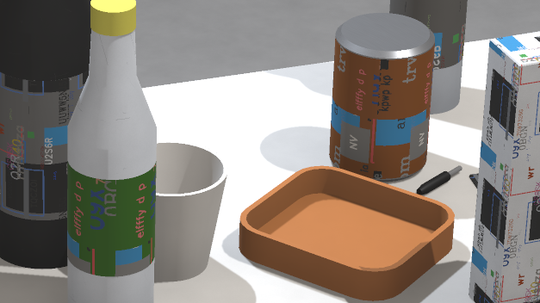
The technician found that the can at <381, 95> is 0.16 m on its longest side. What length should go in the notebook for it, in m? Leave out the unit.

0.16

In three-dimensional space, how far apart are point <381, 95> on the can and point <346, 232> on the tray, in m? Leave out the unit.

0.14

